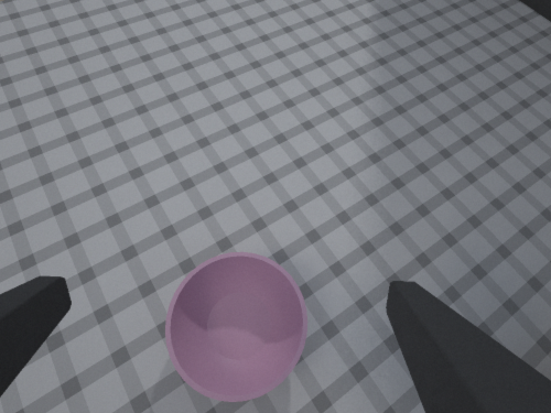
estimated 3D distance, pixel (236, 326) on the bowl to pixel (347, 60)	31 cm
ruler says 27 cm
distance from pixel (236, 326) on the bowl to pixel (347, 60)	27 cm
